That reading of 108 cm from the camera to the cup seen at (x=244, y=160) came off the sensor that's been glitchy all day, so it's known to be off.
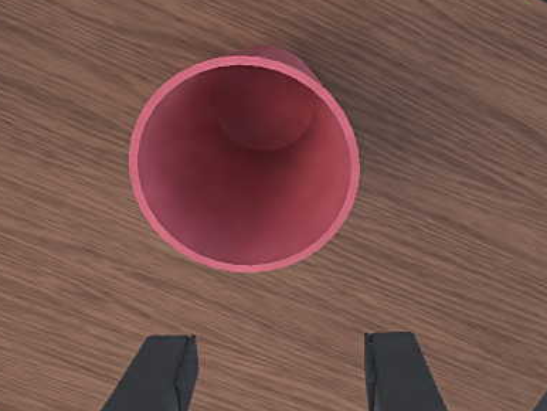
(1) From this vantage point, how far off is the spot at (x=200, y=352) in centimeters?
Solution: 38.2 cm
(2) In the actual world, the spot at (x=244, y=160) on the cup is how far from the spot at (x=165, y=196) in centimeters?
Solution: 7.6 cm
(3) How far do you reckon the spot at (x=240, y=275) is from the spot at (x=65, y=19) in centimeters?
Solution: 16.4 cm
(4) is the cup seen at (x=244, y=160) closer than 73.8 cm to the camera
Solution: yep
